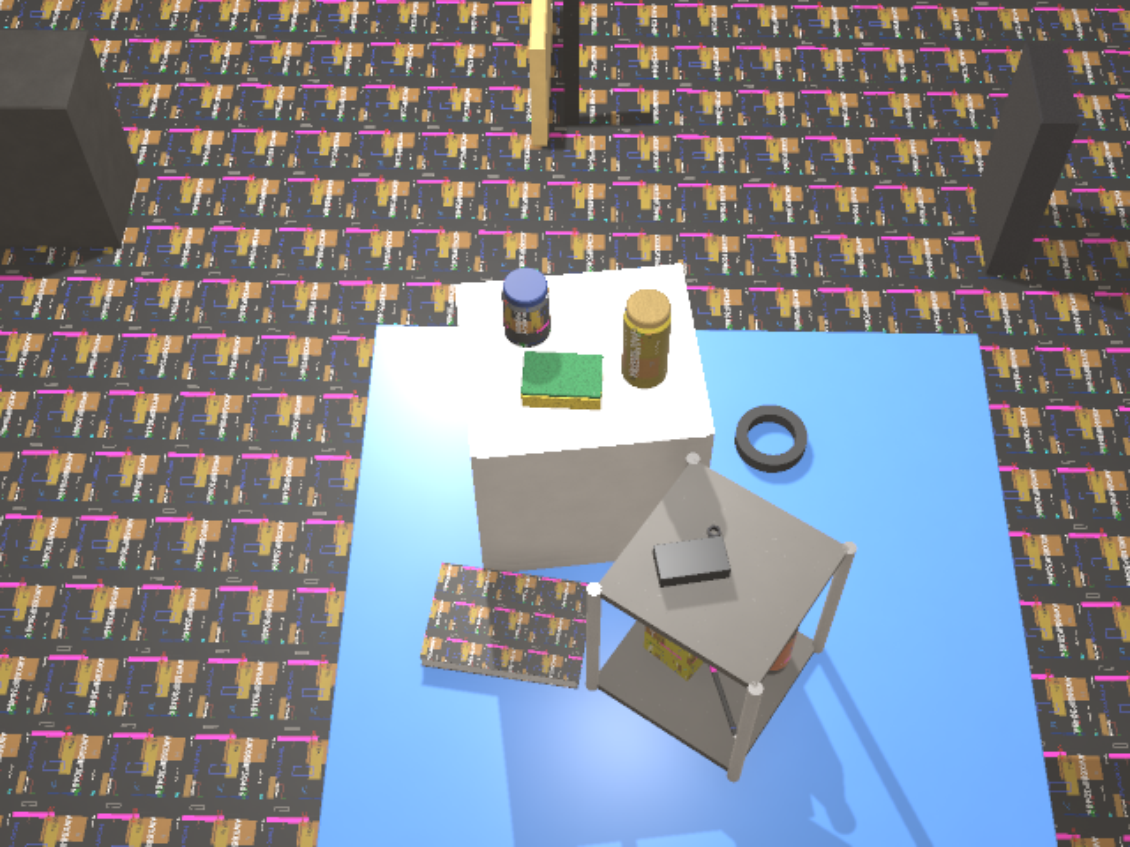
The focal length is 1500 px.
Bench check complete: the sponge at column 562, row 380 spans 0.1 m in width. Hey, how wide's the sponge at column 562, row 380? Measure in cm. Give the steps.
Actual size = 10.0 cm, as given
No estimate is needed, so the answer is 10.0 cm.
